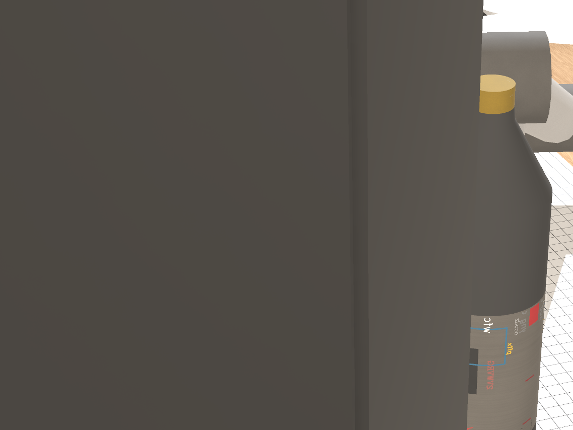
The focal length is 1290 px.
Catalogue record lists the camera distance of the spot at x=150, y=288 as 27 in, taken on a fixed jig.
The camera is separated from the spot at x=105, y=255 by 27.1 in.
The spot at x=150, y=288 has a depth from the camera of 27 in.
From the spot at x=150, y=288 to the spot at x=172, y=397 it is 2.7 in.
